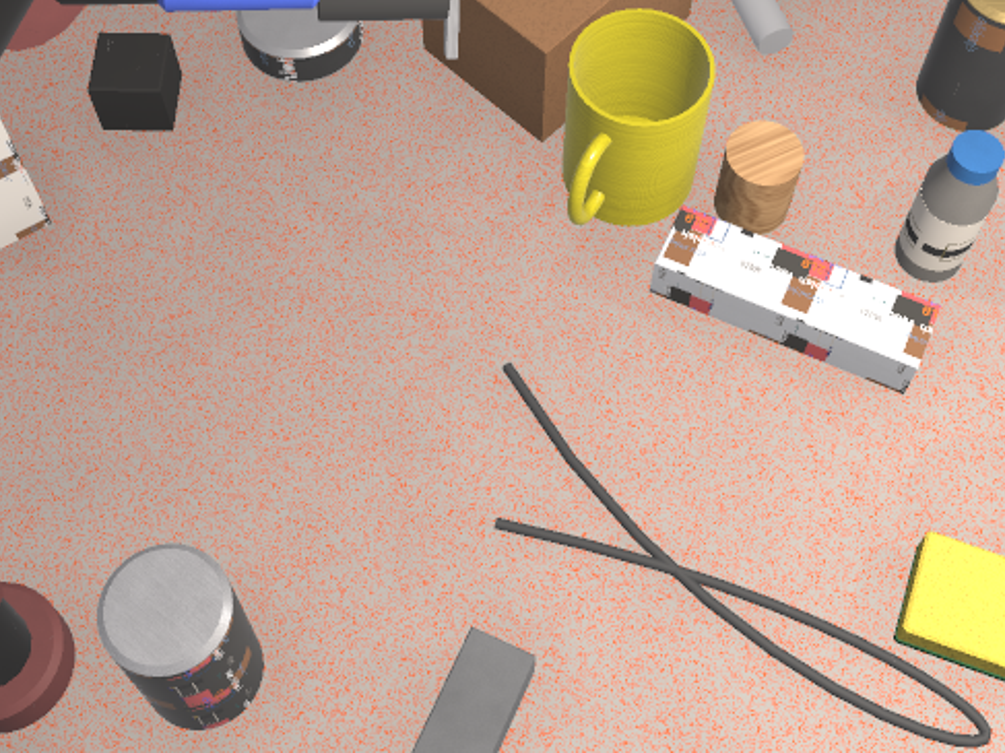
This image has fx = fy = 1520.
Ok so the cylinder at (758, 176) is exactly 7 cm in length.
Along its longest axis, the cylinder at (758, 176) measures 7 cm.
